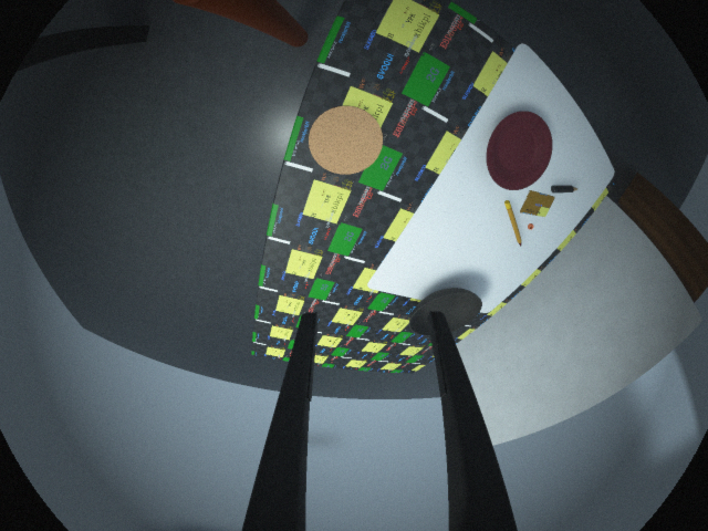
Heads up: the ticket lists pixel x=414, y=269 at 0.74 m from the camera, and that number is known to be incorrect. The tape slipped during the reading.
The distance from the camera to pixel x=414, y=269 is 0.505 m.
